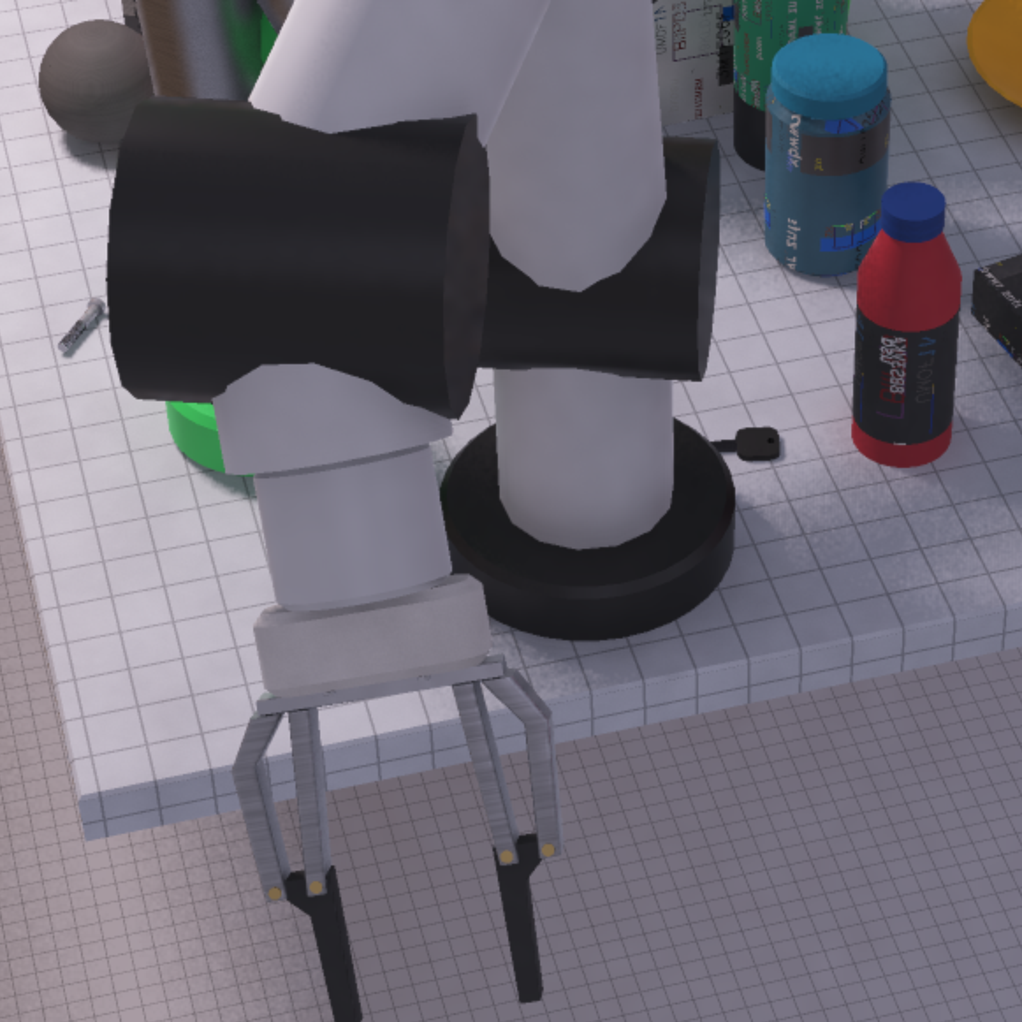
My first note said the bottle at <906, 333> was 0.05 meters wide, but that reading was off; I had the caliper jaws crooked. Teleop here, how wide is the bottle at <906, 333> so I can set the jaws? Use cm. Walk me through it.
Distance: about 163.0 cm
Edges: (855, 322), (957, 326)
Apparent span = sqrt((957 - 855)^2 + (326 - 322)^2) = 102 px
Focal length: about 3420 px
True span = distance * apparent span / focal length = 163.0 * 102 / 3420 = 4.9 cm
